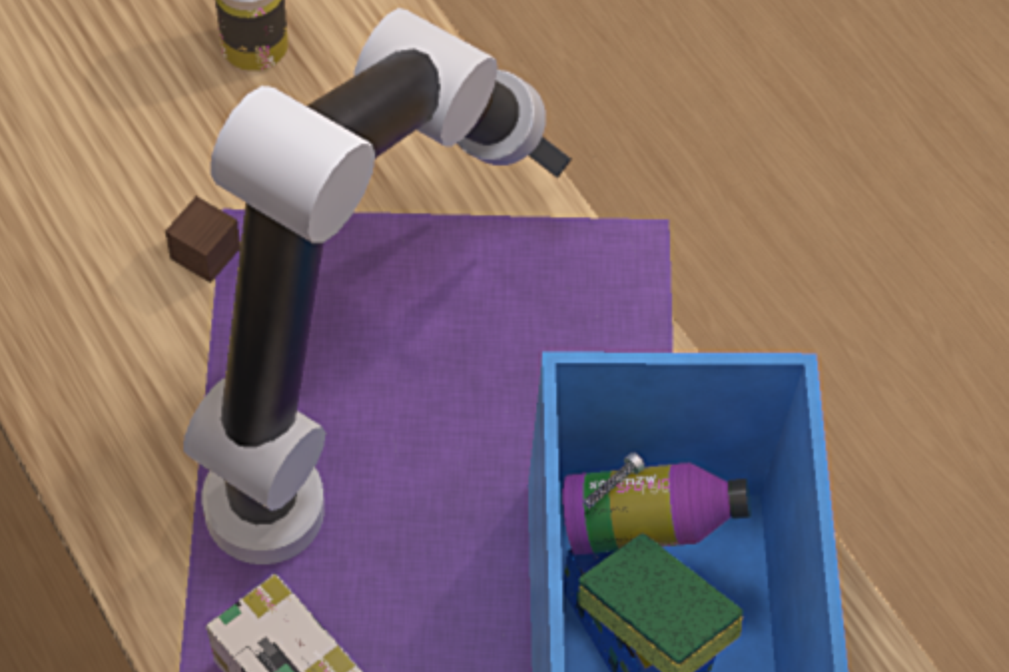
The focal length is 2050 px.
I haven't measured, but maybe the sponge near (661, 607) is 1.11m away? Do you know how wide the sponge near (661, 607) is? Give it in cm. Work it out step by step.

Depth: about 148.1 cm
Edge pixels: (628, 645), (689, 571)
Span in pixels = sqrt((689 - 628)^2 + (645 - 571)^2) = 96 px
Real span = depth * span in pixels / focal length = 148.1 * 96 / 2050 = 6.9 cm
